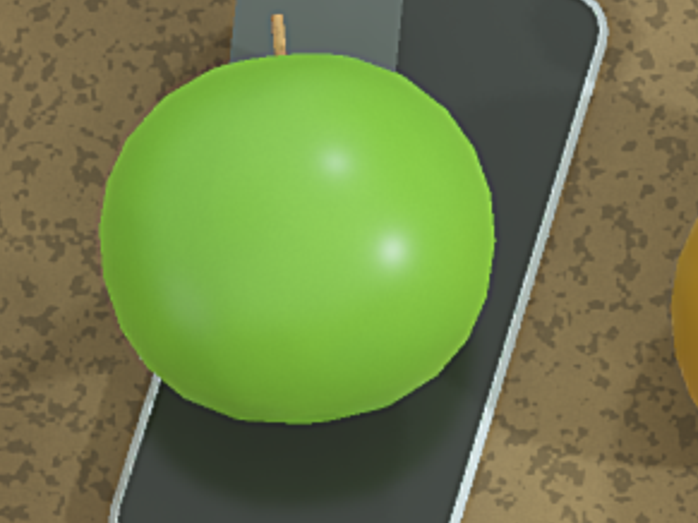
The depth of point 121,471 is 1.09m.
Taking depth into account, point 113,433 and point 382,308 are 0.11m apart.
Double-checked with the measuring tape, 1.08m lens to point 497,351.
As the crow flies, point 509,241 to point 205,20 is 0.09m.
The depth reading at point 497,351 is 1.08m.
